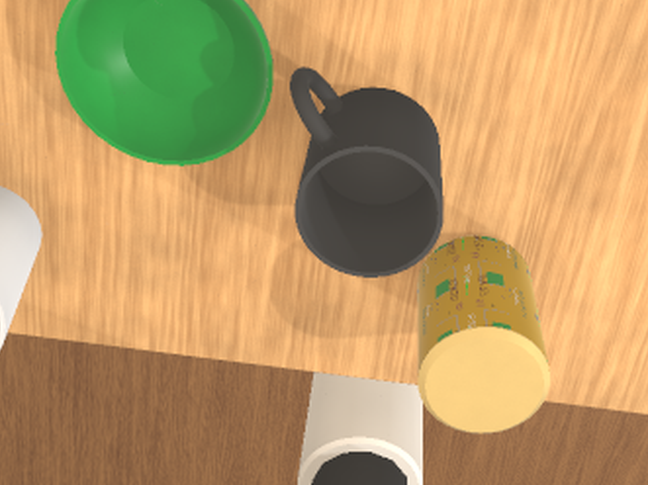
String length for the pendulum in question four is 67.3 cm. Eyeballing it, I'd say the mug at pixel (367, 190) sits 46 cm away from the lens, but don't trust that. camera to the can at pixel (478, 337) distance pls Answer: Its depth is about 51 cm.
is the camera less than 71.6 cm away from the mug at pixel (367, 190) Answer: Yes.
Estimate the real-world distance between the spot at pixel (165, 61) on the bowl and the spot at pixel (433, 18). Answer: That's roughly 15.5 cm.
